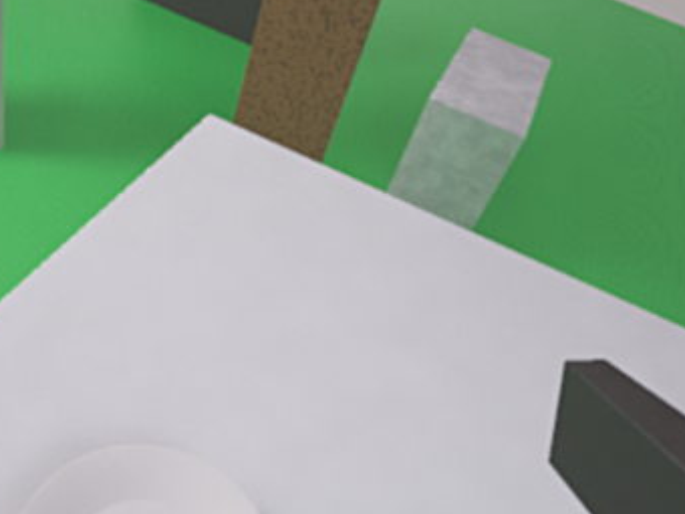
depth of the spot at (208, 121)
The depth is 100.5 centimeters.
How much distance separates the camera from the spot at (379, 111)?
Around 257 centimeters.
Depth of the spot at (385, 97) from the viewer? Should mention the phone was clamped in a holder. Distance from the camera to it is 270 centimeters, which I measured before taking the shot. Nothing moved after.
You said it's 270 centimeters.
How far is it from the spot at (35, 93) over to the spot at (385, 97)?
It comes to 120.9 centimeters.
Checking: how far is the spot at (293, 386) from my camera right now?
70.4 centimeters from the camera.
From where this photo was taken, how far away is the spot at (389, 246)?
That's 93 centimeters.
